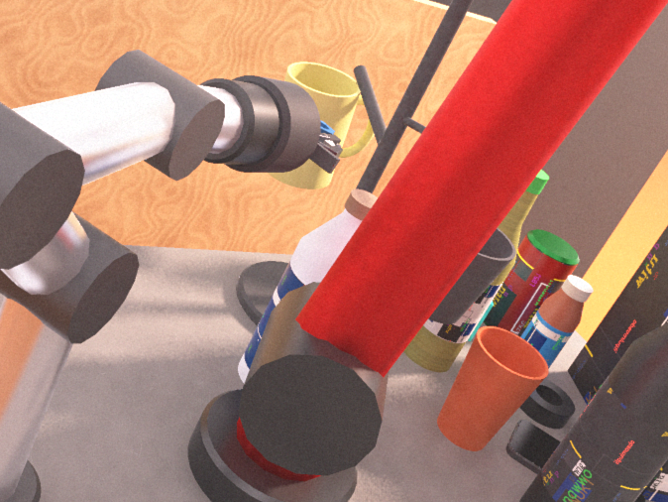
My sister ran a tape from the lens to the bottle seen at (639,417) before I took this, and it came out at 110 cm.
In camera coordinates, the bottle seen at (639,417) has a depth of 110 cm.
